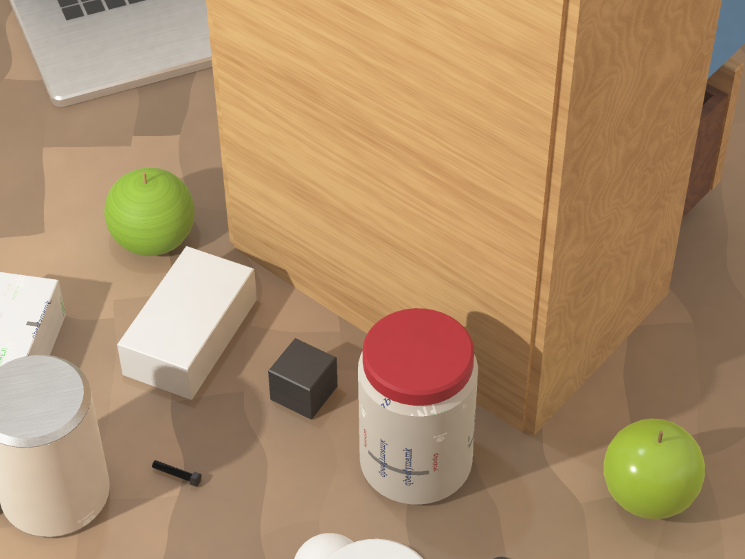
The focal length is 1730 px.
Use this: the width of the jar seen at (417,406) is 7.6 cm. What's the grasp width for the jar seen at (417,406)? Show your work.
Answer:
Real size ≈ 7.6 cm (your figure)
So the width is 7.6 cm.
